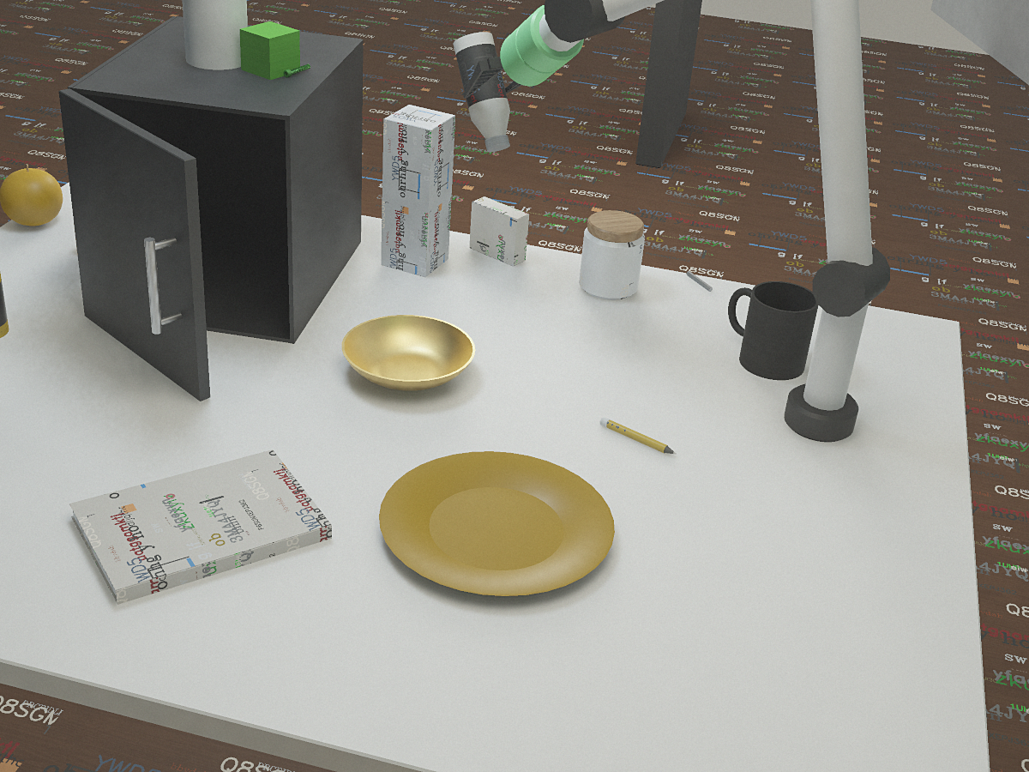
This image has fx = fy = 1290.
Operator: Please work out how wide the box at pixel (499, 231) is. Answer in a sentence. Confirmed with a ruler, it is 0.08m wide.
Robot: It's 0.08m.
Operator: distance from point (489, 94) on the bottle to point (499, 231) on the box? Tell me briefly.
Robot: 0.22m
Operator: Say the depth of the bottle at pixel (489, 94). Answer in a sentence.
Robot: It's 1.45m away.
